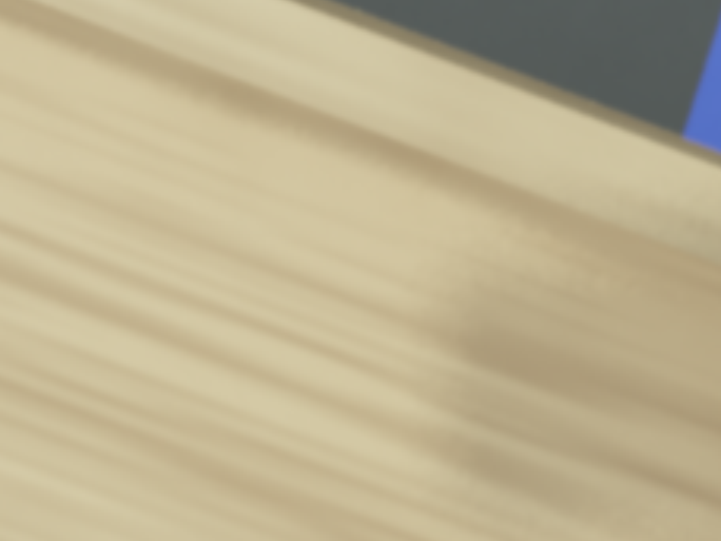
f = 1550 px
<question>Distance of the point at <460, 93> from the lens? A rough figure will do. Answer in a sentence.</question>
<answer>The camera is 5 inches from the point at <460, 93>.</answer>
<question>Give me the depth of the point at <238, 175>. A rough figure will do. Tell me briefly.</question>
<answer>7 inches, roughly.</answer>
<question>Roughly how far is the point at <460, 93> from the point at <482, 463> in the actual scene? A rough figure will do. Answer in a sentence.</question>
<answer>The distance is about 3 inches.</answer>
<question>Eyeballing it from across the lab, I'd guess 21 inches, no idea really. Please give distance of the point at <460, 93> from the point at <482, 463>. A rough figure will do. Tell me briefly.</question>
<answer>Approximately 3 inches.</answer>
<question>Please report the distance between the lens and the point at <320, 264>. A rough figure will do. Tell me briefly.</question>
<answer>Approximately 7 inches.</answer>
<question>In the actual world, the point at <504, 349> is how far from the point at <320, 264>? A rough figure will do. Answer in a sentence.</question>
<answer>It's about 1 inch.</answer>
